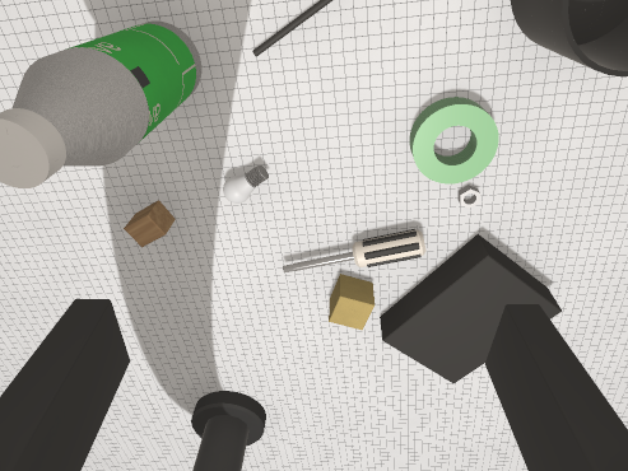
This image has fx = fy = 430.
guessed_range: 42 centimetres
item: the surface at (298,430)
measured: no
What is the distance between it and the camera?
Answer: Approximately 56.5 centimetres.
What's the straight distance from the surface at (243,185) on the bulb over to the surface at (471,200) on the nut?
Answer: Approximately 19.2 centimetres.
